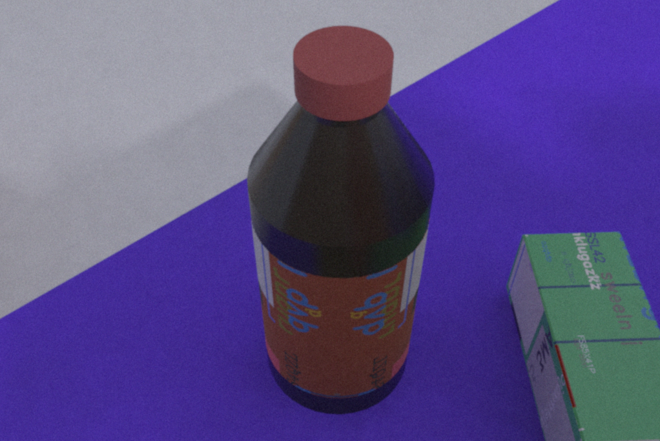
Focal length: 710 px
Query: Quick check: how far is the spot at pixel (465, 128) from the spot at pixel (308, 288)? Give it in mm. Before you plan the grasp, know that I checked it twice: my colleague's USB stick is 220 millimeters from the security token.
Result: 229 millimeters
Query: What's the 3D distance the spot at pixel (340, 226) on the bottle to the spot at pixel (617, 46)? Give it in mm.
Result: 360 millimeters
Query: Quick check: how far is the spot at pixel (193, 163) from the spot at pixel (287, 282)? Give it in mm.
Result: 1242 millimeters
